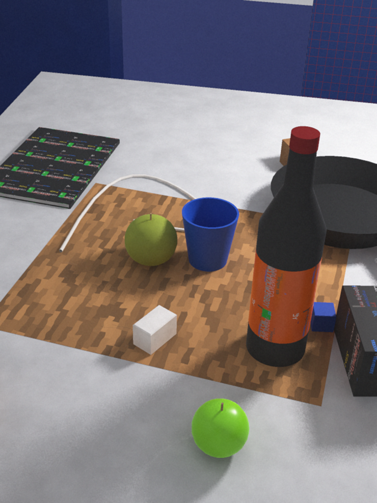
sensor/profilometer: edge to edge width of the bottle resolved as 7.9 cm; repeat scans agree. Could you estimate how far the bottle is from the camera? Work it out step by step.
Actual size = 7.9 cm (your figure)
Opposite edges: (257, 242), (322, 250)
Apparent size = √((322 − 257)² + (250 − 242)²) = 65 px
Focal length ≈ 690 px
Distance = focal length × actual size / apparent size = 690 × 7.9 / 65 = 83.9 cm
